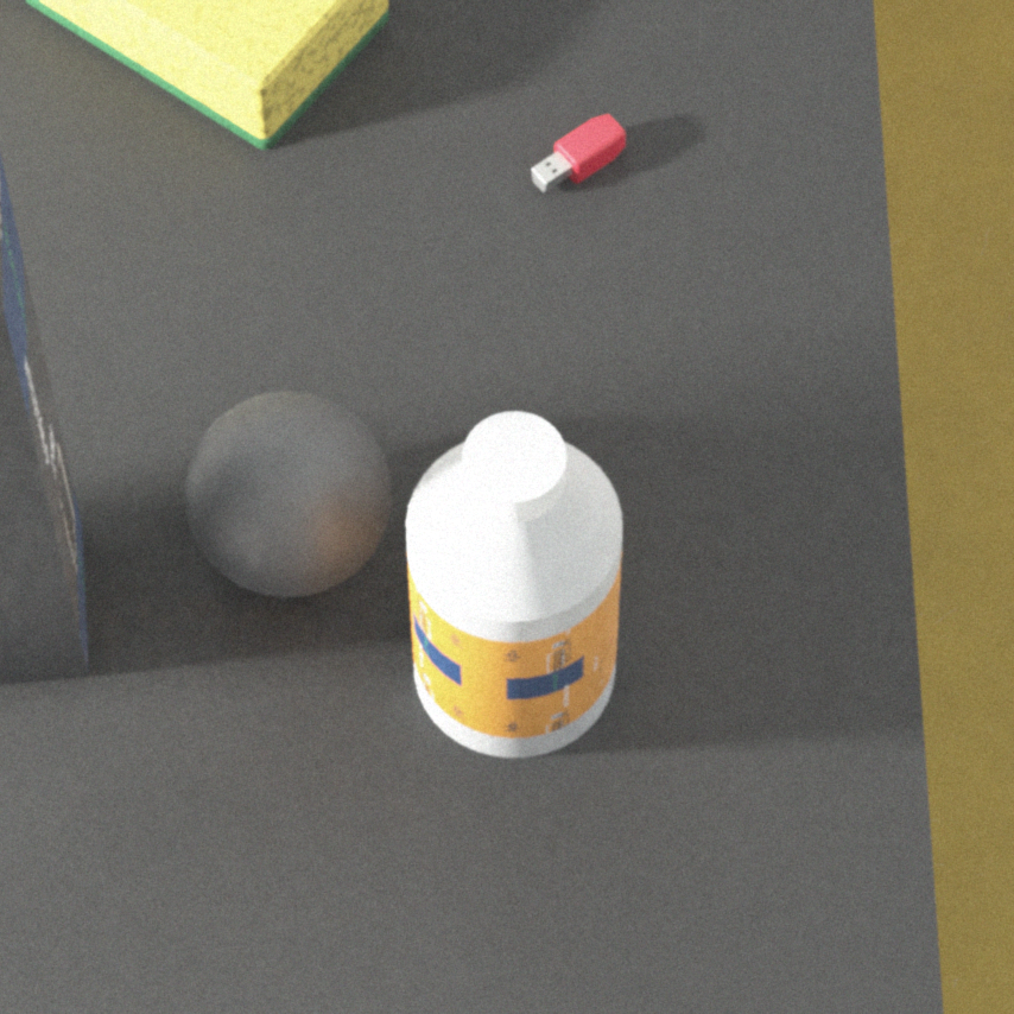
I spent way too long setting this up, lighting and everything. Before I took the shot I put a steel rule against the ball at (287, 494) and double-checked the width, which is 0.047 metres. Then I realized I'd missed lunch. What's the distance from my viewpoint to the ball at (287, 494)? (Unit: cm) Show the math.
Physical size ~ 4.7 cm (your figure)
Edges: (185, 493), (390, 493)
Size in the image = 390 - 185 = 205 px
Focal length ~ 3740 px
Distance from the camera = focal length * physical size / size in the image = 3740 * 4.7 / 205 = 85.7 cm
